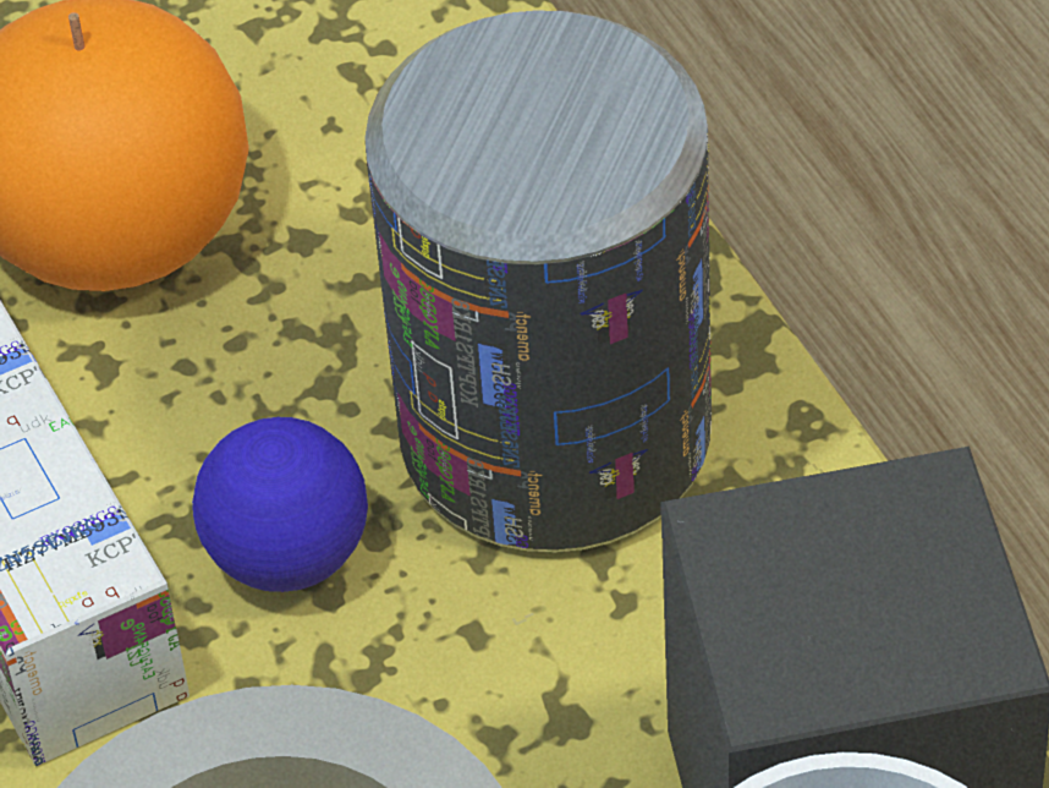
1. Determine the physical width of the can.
Looks like 7.2cm.
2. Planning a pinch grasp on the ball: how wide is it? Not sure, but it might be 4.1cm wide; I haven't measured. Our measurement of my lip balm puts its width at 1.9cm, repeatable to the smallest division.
I'd say 3.9cm.
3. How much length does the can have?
Approximately 12.6cm.
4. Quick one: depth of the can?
About 77.1cm from the camera.
